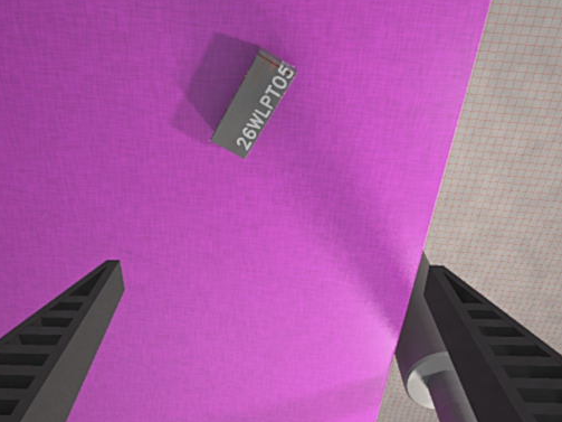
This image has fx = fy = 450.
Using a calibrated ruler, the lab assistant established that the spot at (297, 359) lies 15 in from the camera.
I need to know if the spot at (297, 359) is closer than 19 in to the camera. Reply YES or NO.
YES
